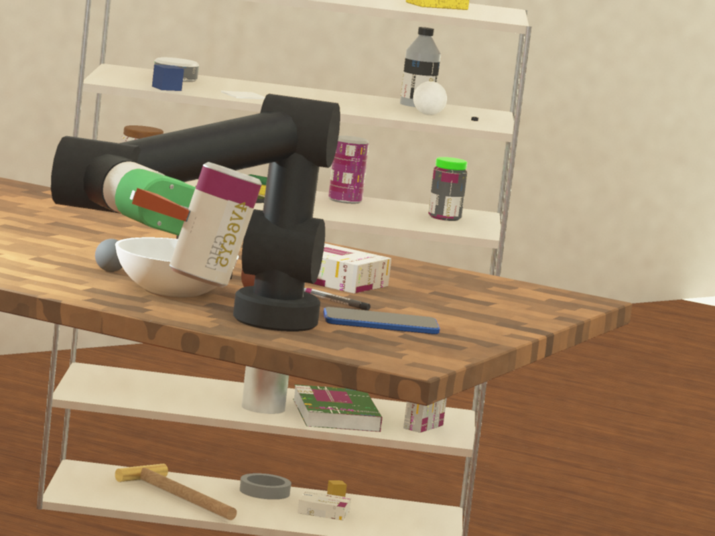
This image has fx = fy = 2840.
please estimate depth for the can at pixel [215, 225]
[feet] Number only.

9.9

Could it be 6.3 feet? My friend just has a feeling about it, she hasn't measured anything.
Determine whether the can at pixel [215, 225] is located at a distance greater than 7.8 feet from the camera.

yep

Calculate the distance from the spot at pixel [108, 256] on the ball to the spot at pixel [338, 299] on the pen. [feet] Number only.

1

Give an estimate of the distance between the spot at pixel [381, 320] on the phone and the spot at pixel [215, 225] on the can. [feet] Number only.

1.8

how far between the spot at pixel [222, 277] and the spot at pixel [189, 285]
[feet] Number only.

1.7

